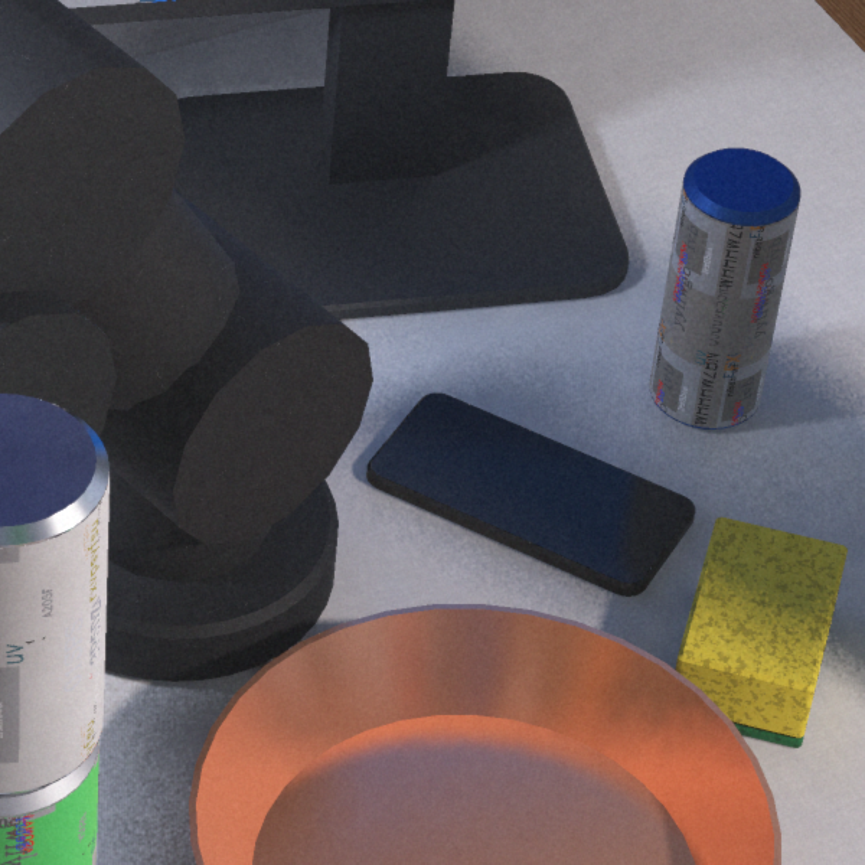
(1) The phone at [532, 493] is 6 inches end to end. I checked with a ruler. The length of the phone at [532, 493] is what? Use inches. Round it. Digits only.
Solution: 6
